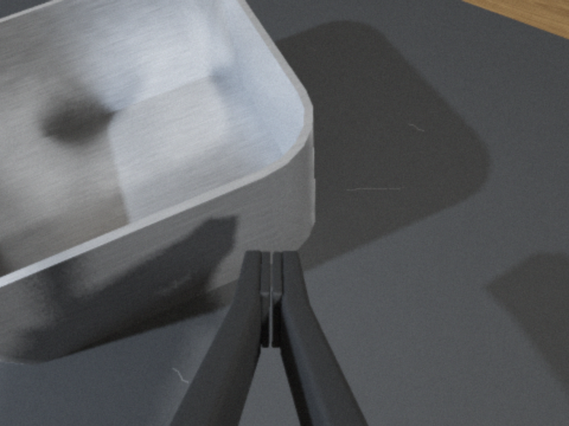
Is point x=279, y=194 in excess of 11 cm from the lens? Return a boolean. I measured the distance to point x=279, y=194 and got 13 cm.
true
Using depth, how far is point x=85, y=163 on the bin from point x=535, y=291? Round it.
25 cm
